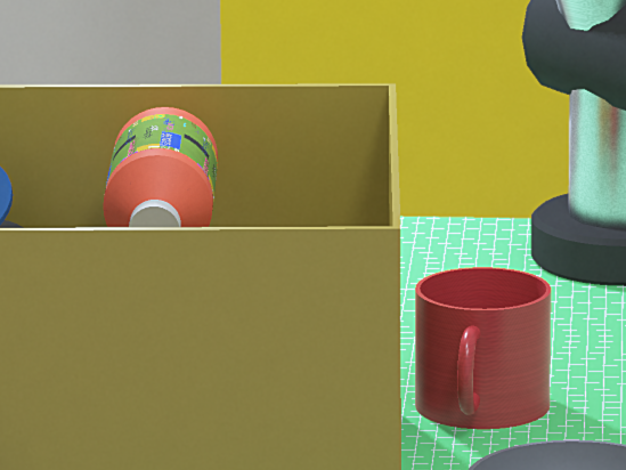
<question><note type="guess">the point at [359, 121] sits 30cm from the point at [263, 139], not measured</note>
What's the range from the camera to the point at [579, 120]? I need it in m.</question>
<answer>2.83 meters</answer>
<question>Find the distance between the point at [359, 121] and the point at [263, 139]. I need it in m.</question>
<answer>0.06 meters</answer>
